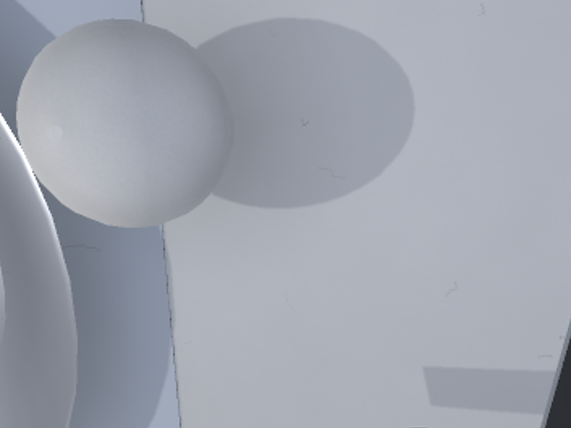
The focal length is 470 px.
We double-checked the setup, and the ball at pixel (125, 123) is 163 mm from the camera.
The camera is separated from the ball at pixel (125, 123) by 163 mm.
